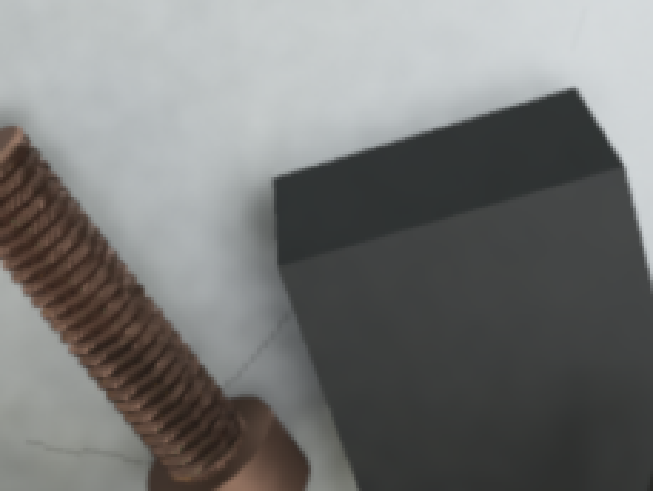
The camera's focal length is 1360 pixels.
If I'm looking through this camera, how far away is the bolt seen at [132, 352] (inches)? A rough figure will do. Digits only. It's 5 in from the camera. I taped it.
5

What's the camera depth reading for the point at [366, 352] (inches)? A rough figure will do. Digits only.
5

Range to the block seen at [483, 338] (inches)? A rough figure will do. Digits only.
5

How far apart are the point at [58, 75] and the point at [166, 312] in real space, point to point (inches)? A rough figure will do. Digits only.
1

